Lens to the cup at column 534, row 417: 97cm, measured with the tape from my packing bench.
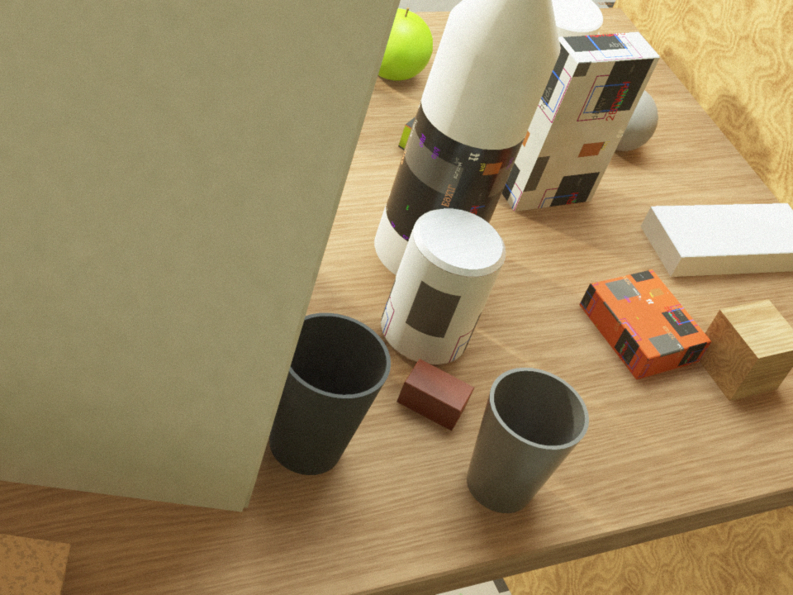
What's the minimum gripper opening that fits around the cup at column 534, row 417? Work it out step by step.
Distance from the camera = 97.0 cm (as stated)
Edges: (484, 411), (556, 469)
Apparent size = √((556 - 484)² + (469 - 411)²) = 92 px
Focal length ≈ 1290 px
Real size = distance from the camera × apparent size / focal length = 97.0 × 92 / 1290 = 6.9 cm
